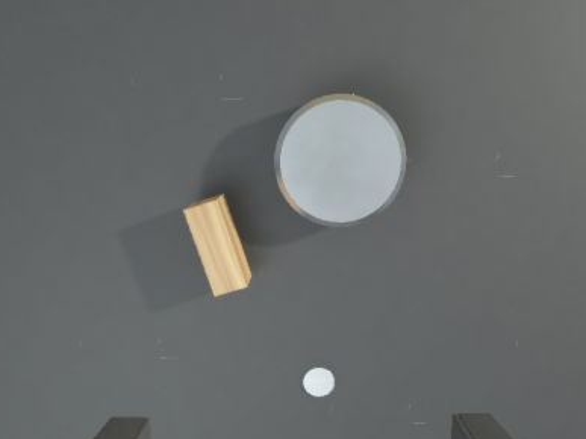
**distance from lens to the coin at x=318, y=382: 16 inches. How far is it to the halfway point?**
8 inches

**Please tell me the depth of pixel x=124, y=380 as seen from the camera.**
About 16.2 inches

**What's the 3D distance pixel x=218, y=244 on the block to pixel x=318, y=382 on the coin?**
About 5.2 inches

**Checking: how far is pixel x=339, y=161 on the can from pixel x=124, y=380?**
About 9.1 inches

